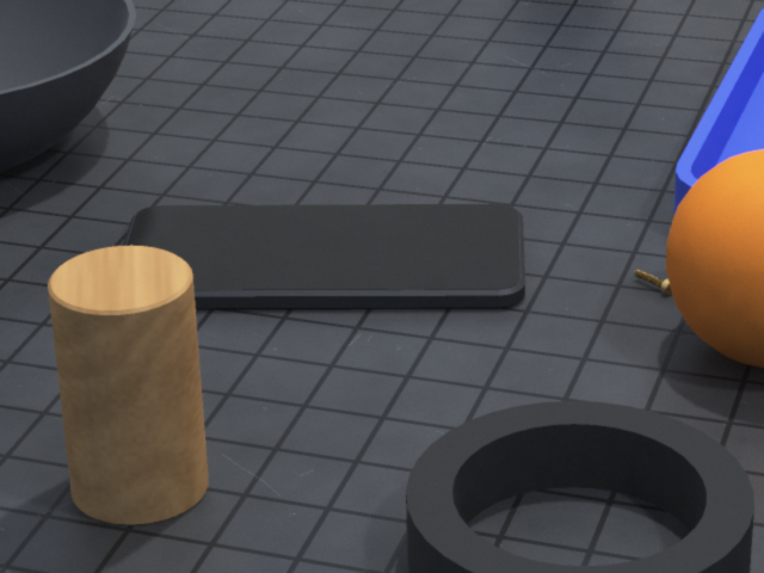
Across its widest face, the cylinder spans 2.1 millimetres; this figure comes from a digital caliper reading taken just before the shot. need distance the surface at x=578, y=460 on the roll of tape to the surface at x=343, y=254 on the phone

169 millimetres

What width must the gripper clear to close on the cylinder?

Roughly 43 millimetres. The 2.1 millimetres figure must have the wrong number or unit.

